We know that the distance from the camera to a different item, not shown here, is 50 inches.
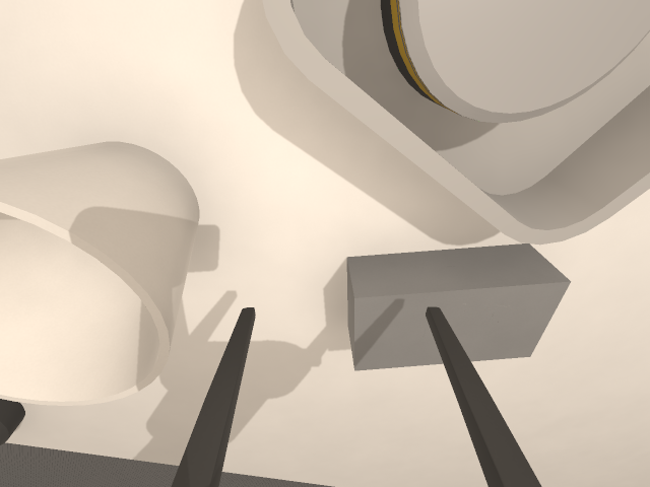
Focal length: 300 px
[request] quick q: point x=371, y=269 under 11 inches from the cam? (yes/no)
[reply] yes
